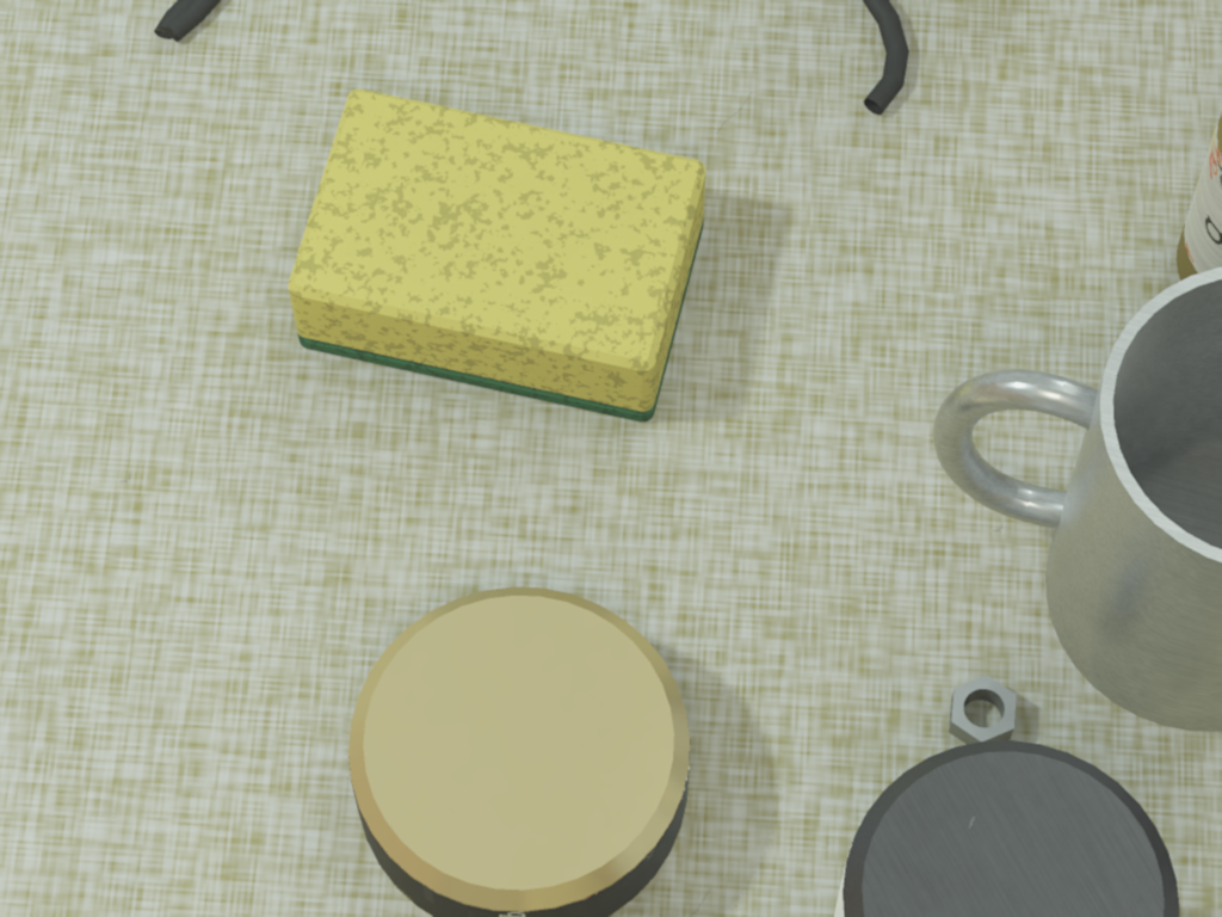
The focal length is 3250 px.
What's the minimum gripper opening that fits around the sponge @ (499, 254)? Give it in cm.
7.2
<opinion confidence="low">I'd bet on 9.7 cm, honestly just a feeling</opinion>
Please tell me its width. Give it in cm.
7.2
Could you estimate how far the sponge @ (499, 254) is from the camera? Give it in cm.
86
